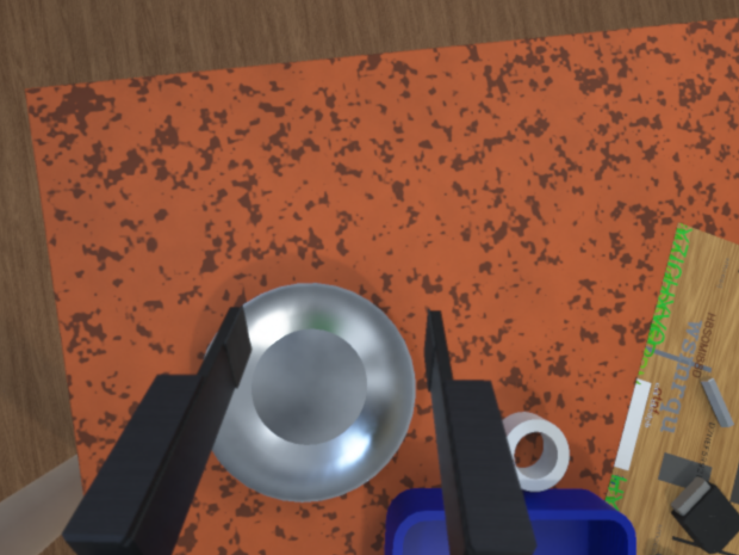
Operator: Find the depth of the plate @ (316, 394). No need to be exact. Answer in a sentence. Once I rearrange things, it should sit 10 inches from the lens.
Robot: Measured from the camera, the plate @ (316, 394) is 11 inches away.
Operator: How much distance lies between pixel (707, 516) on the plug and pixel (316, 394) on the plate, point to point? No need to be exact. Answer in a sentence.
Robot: A string stretched from pixel (707, 516) on the plug to pixel (316, 394) on the plate would measure 12 inches.
